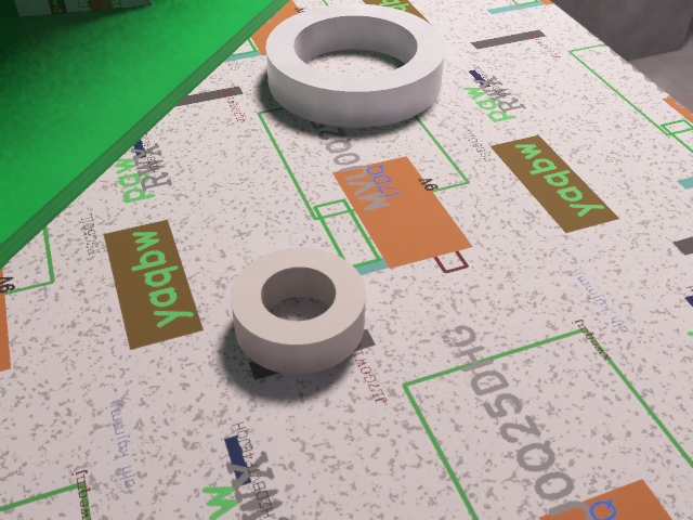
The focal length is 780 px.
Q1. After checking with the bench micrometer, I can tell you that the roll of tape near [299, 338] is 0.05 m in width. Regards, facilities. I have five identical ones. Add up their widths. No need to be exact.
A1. That would be 0.25 m.

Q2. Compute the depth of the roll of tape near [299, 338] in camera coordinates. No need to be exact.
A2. Depth: 0.29 m.

